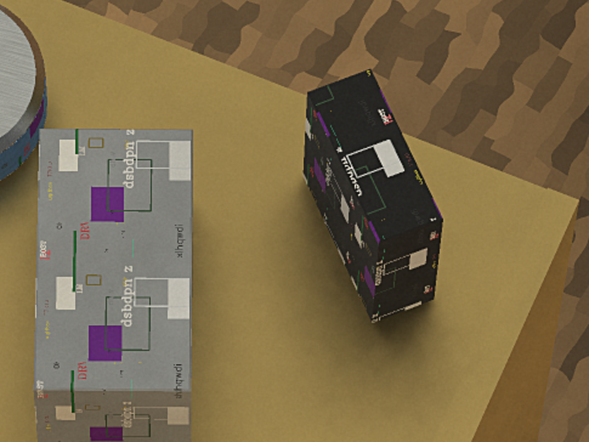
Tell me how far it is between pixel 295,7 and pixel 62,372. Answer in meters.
Approx. 0.53 metres.
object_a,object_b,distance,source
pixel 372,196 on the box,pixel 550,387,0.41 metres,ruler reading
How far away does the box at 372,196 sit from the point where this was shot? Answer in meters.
Approx. 1.96 metres.
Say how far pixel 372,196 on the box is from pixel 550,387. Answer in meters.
0.41 metres.
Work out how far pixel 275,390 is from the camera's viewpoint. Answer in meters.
Approx. 2.02 metres.
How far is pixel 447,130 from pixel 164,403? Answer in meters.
Approx. 0.49 metres.
